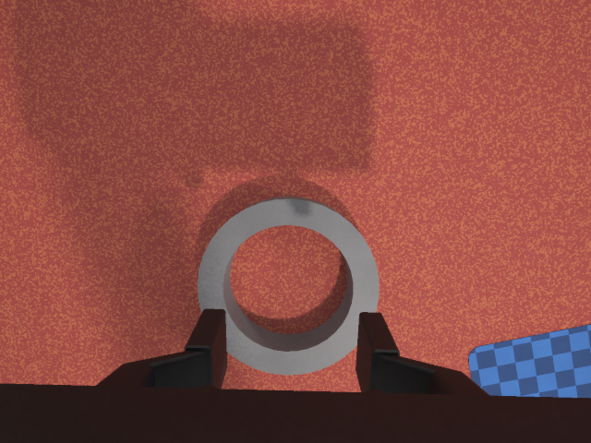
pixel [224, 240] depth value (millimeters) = 210
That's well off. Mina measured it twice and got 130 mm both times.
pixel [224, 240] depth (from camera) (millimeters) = 130
